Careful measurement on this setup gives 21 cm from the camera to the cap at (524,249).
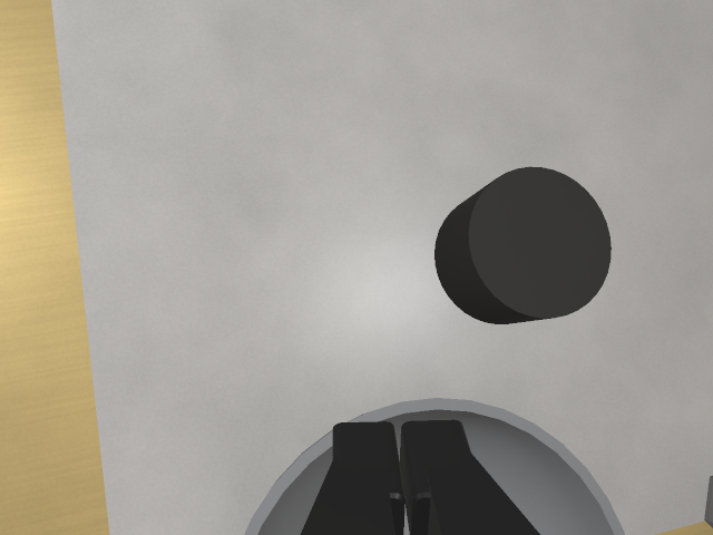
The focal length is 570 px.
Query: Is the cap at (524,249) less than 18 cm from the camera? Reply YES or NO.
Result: NO
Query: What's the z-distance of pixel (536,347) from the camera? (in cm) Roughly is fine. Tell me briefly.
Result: 25 cm from the camera.
